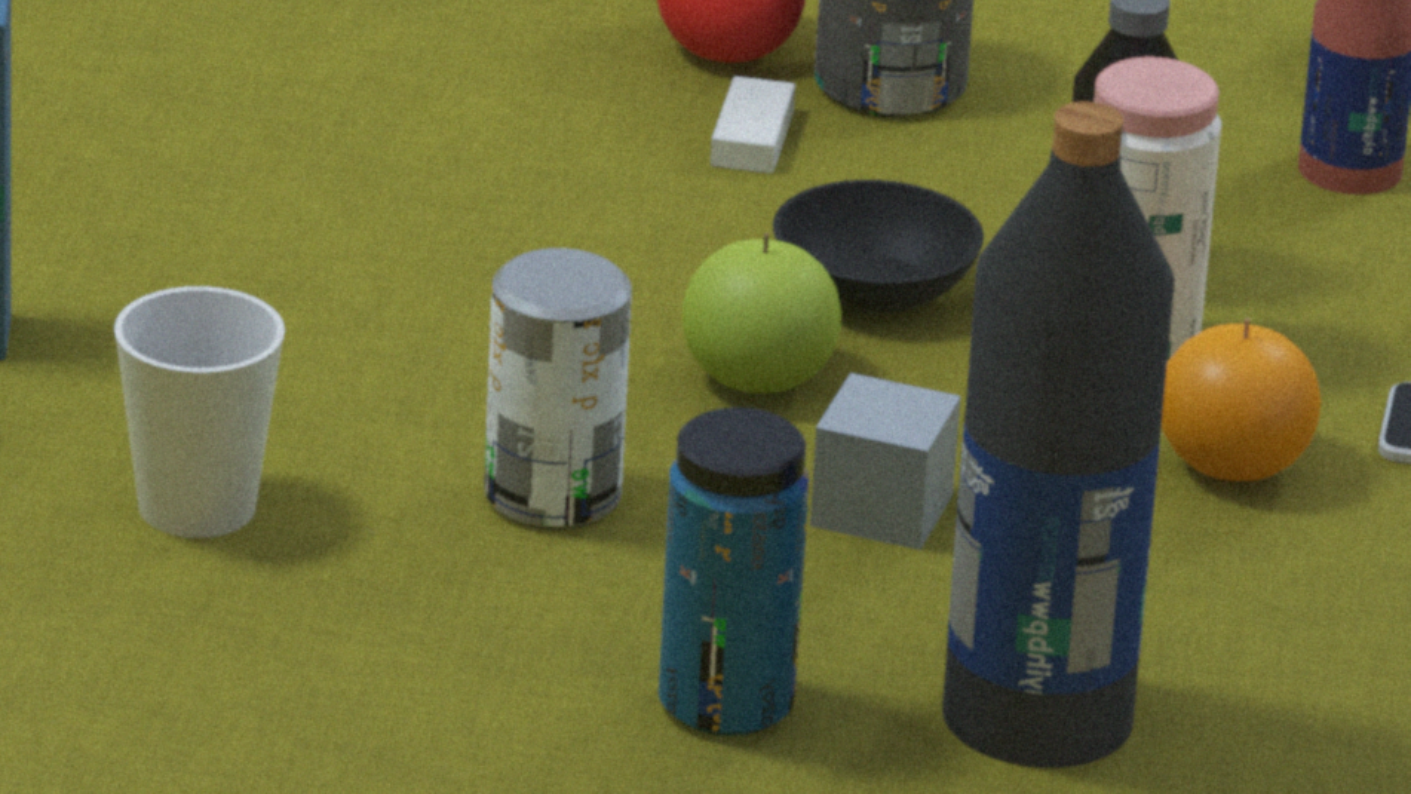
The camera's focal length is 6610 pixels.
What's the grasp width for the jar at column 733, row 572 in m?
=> 0.06
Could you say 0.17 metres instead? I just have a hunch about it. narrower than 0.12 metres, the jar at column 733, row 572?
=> yes
